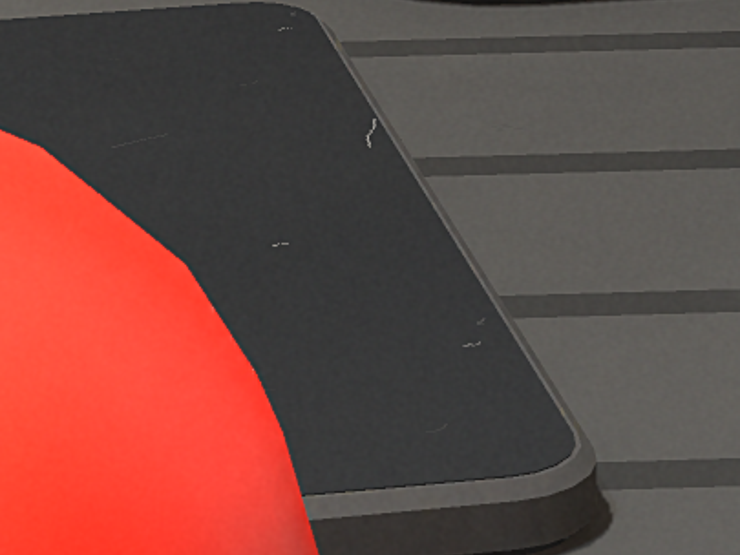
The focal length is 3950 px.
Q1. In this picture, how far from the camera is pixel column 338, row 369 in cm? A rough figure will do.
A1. roughly 39 centimetres

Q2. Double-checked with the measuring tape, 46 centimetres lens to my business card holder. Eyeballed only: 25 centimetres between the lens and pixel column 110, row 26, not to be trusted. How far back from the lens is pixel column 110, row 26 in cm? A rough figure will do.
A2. roughly 49 centimetres

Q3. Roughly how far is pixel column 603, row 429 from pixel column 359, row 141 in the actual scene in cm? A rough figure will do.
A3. roughly 7 centimetres

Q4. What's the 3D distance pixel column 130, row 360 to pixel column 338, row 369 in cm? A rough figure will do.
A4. roughly 14 centimetres

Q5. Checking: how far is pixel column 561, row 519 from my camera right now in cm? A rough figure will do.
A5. roughly 37 centimetres

